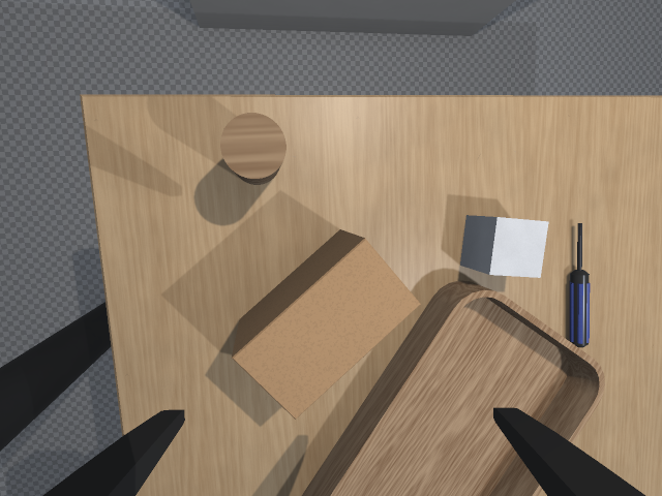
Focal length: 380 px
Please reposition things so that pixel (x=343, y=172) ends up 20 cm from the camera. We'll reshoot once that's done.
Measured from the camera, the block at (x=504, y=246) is 26.6 cm away.
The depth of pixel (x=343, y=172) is 28.1 cm.
